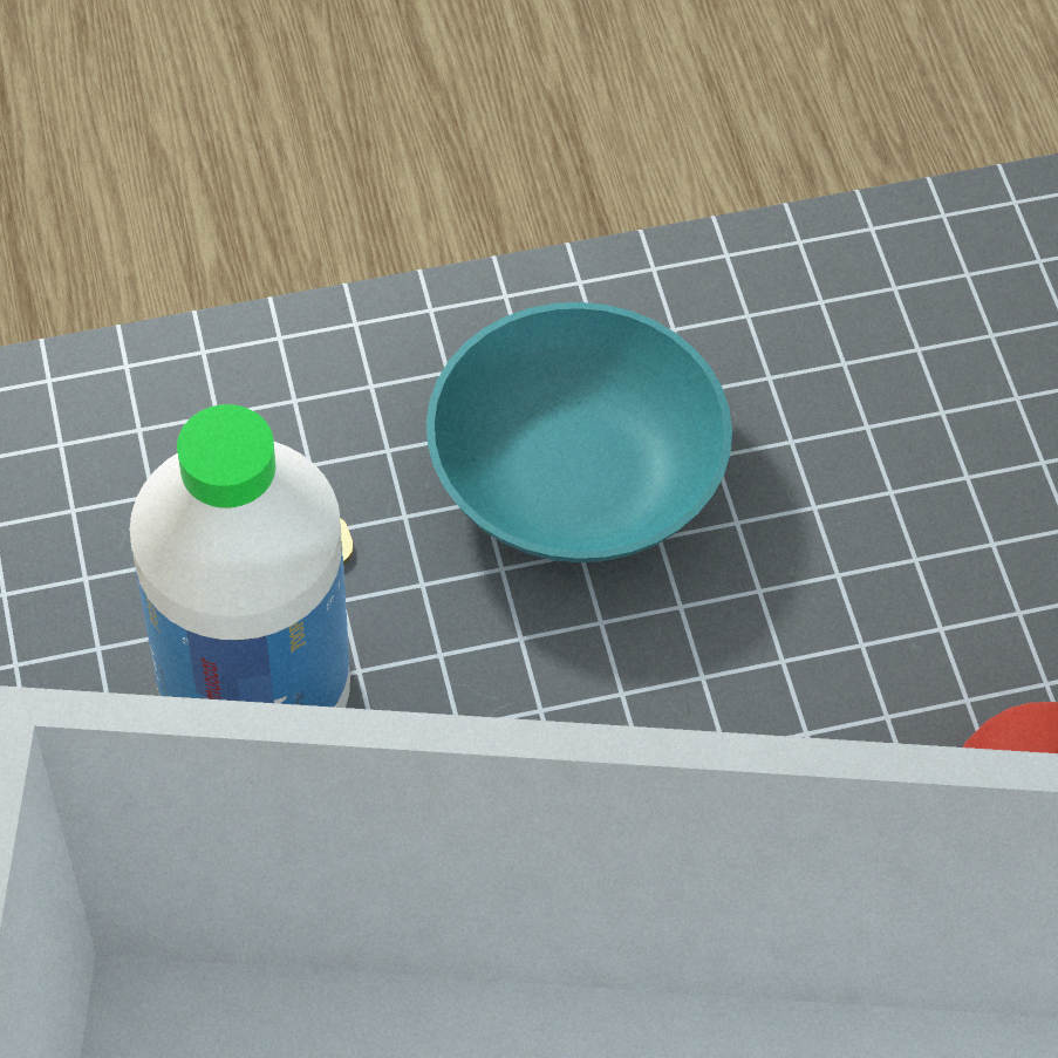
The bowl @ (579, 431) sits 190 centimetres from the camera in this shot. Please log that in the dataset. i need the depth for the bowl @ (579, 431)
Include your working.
Distance from the camera ≈ 190.0 cm (given)
There's nothing to calculate: the depth is 190.0 cm.
